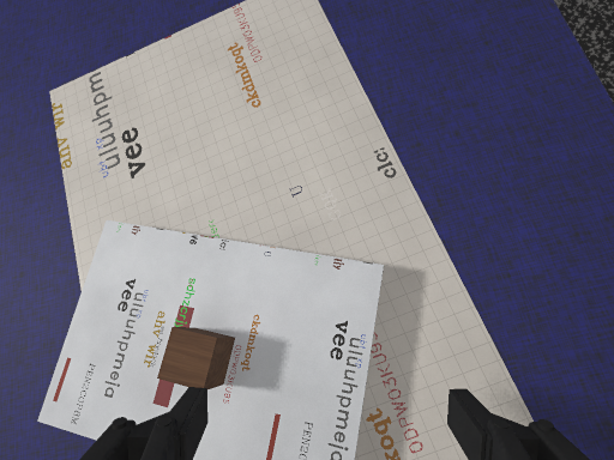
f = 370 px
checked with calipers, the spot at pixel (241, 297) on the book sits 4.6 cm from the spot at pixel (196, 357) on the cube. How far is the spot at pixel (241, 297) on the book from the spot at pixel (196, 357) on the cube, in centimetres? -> Straight line: 4.6 centimeters.
